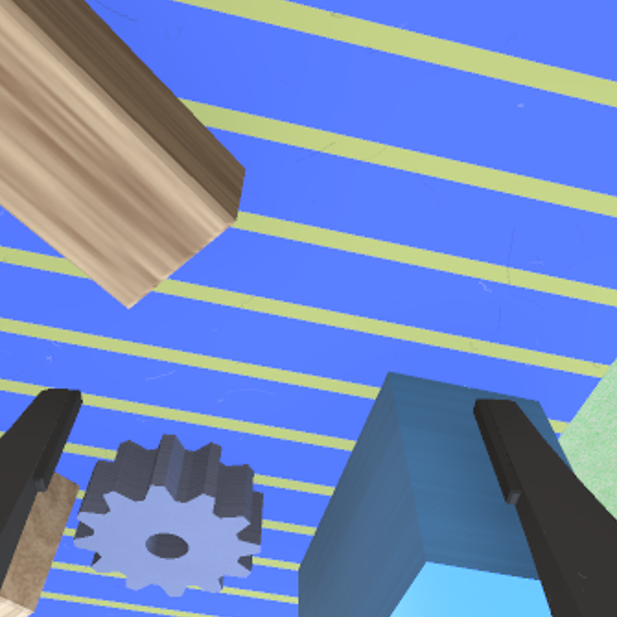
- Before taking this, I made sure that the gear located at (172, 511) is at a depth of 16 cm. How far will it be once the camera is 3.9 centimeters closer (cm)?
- It works out to 12.1 centimeters.
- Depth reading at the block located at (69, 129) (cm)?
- The camera is 9 centimeters from the block located at (69, 129).
